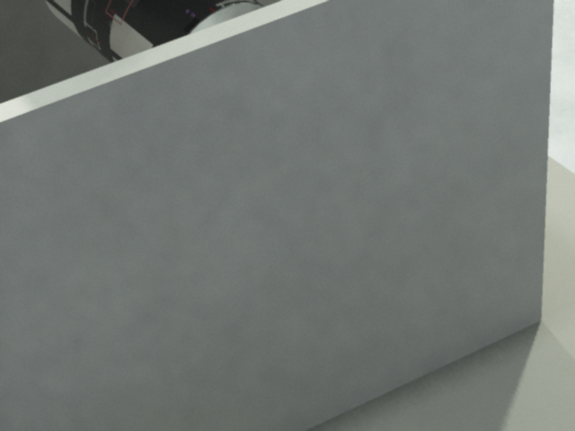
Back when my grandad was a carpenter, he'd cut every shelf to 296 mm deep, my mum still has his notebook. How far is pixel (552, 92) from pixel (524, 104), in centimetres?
Close to 185.8 cm.
